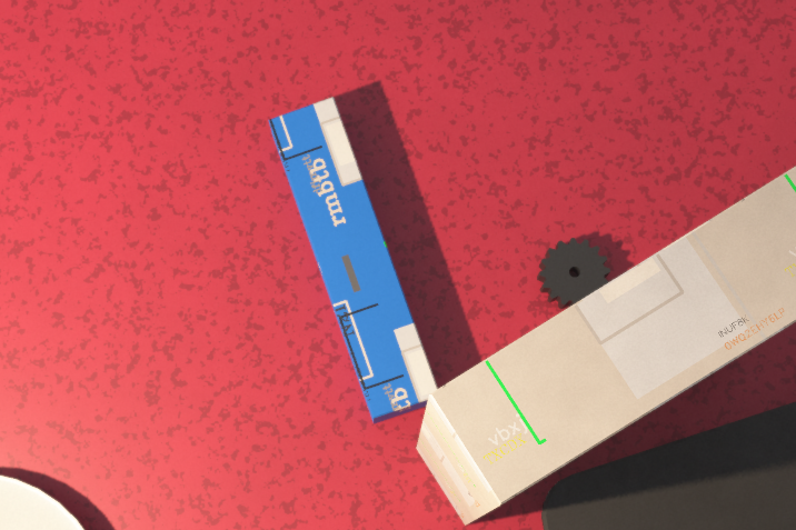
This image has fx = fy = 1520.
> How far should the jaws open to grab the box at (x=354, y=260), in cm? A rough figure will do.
4 centimetres
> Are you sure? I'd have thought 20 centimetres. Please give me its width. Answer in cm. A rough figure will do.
4 centimetres
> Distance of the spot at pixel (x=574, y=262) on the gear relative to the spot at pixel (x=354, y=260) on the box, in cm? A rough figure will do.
13 centimetres
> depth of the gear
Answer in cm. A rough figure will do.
90 centimetres
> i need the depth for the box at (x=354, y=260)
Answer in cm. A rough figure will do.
89 centimetres
